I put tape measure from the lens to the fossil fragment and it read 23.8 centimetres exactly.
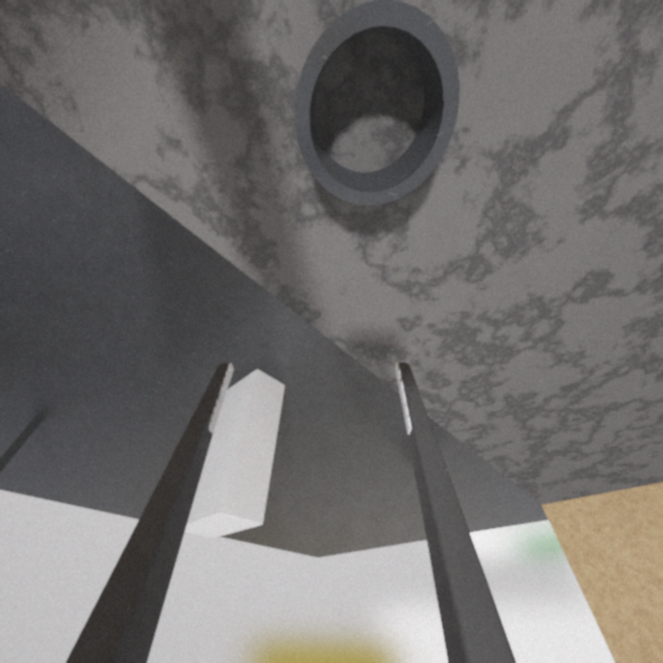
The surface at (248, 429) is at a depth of 126.9 centimetres.
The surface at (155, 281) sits 113.2 centimetres from the camera.
